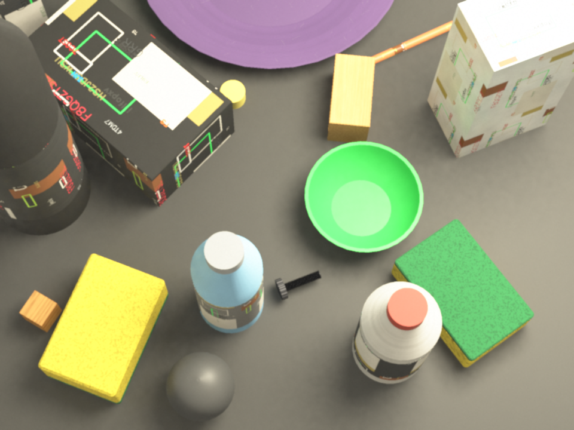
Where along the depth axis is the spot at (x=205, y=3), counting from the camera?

About 101.3 cm from the camera.

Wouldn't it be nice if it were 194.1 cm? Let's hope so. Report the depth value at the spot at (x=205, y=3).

Roughly 101.3 cm.

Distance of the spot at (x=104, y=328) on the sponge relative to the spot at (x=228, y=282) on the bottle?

Roughly 13.5 cm in a straight line.

